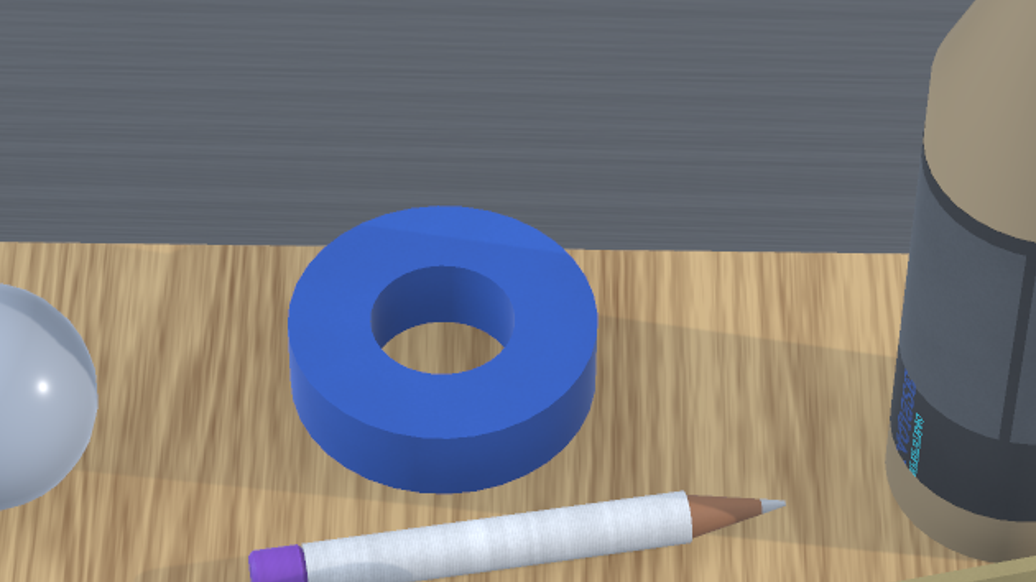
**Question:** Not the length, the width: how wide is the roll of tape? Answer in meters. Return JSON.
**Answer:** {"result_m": 0.068}

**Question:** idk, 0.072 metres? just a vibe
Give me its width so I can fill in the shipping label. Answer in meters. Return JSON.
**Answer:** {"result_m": 0.068}

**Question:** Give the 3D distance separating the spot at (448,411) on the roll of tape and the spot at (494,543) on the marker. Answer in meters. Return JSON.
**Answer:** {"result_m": 0.032}

